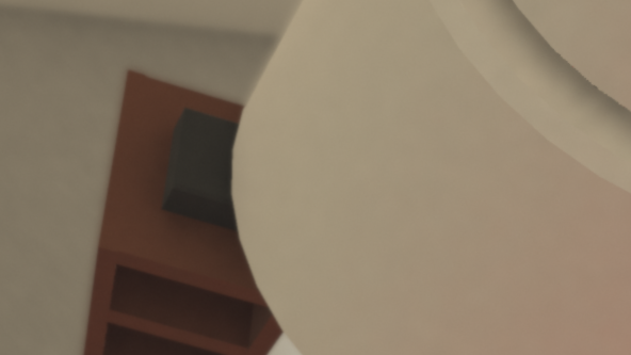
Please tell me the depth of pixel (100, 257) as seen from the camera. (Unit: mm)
381
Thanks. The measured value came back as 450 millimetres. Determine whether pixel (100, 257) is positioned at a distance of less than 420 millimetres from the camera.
no
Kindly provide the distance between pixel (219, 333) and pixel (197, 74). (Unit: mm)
4338
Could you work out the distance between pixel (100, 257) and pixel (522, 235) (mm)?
83
